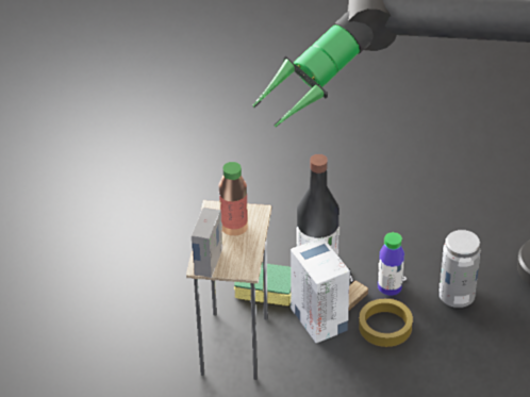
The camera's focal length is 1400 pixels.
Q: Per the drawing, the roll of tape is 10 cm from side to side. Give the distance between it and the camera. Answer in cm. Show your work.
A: Actual span = 10.0 cm, as given
Edges: (359, 323), (411, 323)
Span in the image = 411 − 359 = 52 px
Distance from the camera = focal length × actual span ÷ span in the image = 1400 × 10.0 ÷ 52 = 269.2 cm
